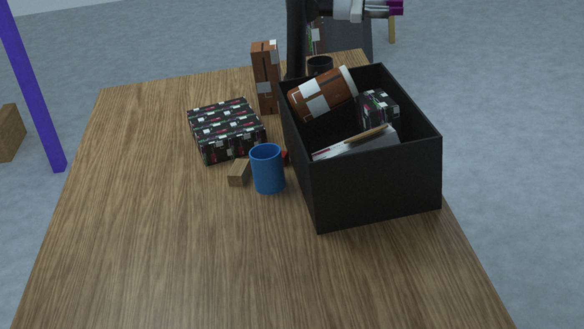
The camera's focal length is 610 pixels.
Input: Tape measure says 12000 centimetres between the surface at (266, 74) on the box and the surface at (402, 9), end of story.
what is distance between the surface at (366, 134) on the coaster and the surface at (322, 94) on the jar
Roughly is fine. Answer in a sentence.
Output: It's about 18 centimetres.
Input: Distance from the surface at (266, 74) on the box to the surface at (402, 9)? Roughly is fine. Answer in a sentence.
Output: I think there's been a mix-up: it looks like 39 centimetres, not 12000 centimetres.
